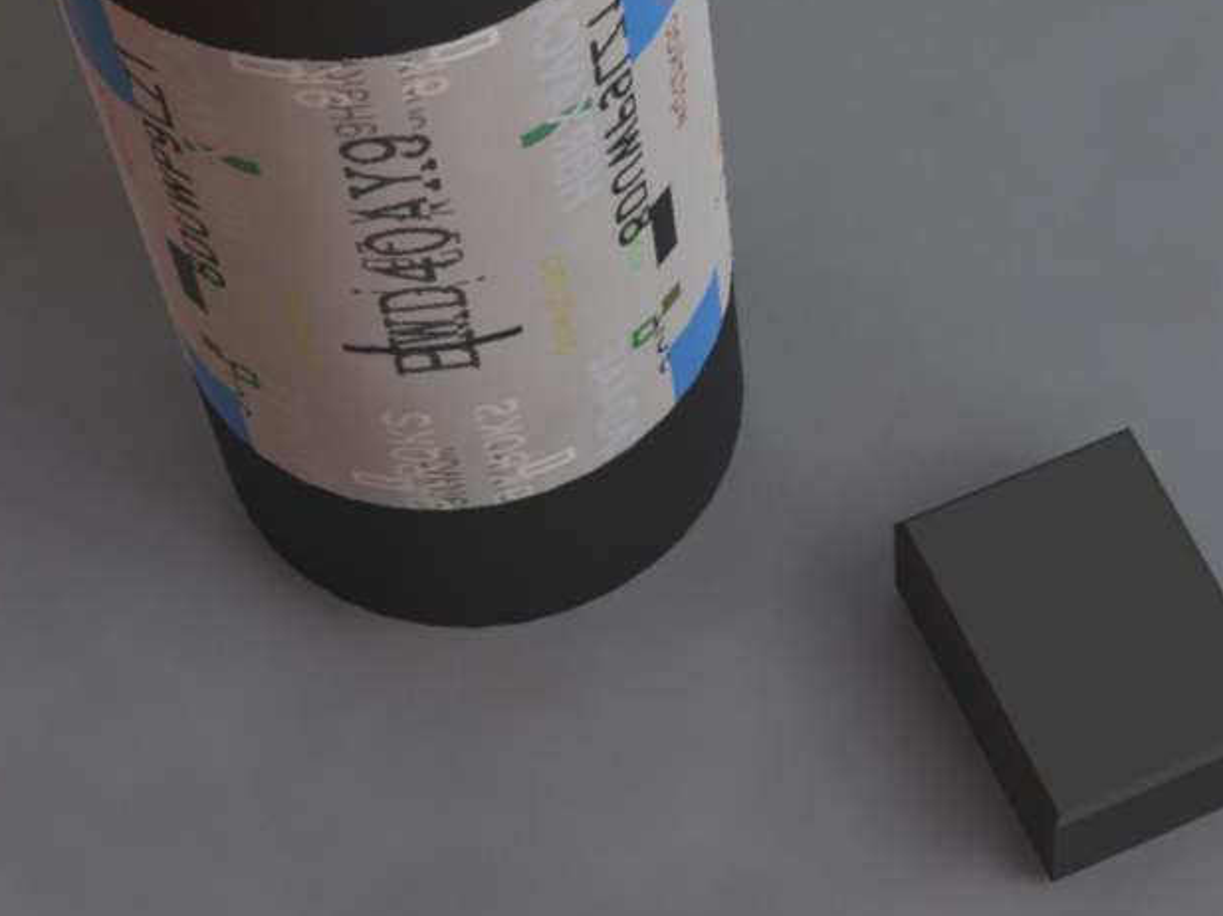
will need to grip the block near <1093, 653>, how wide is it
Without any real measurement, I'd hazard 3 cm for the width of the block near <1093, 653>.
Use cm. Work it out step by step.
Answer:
Distance ≈ 56.8 cm
Edge pixels: (966, 717), (1217, 585)
Apparent size = √((1217 - 966)² + (717 - 585)²) = 284 px
Focal length ≈ 3620 px
Physical size = distance · apparent size / focal length = 56.8 · 284 / 3620 = 4.5 cm
